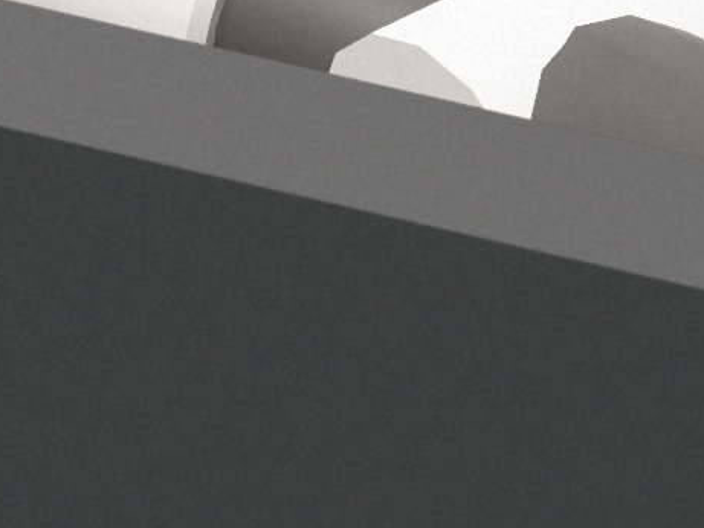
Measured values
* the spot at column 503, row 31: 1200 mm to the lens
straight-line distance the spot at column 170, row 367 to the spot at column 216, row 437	15 mm
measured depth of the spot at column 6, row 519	709 mm
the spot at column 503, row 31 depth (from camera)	1200 mm
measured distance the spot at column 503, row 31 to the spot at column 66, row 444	520 mm
